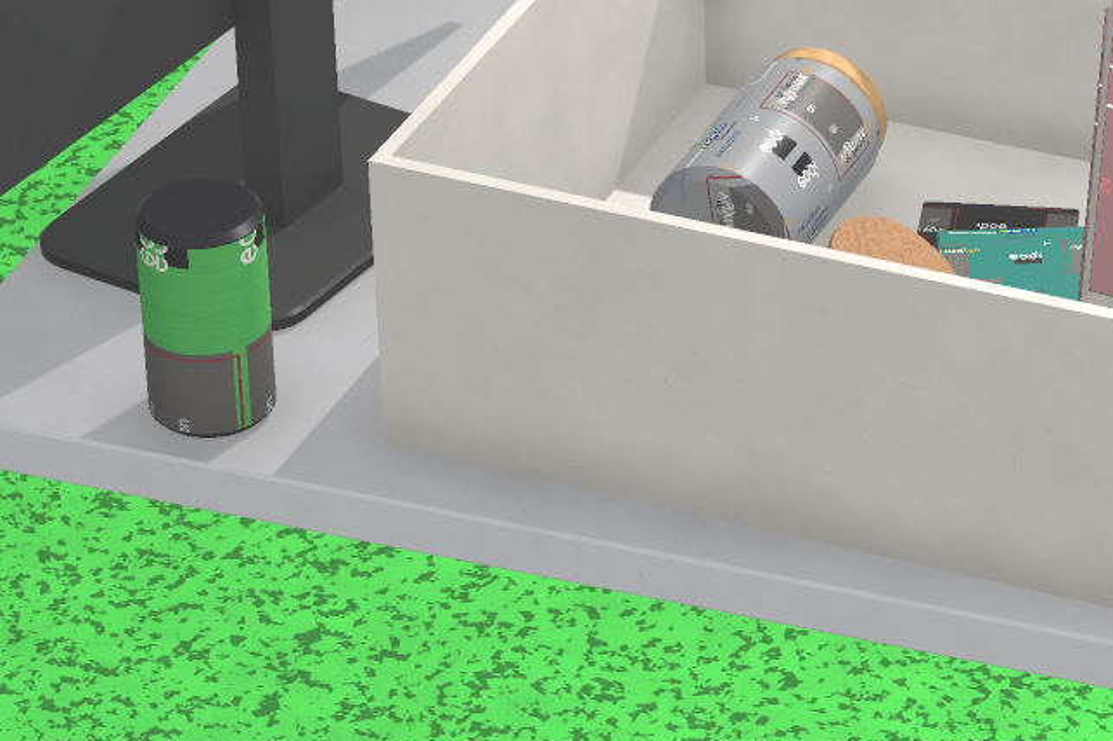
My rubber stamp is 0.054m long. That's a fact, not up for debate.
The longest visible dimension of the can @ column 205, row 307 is 0.13m.
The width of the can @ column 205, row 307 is 0.06m.
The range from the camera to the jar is 3.43m.
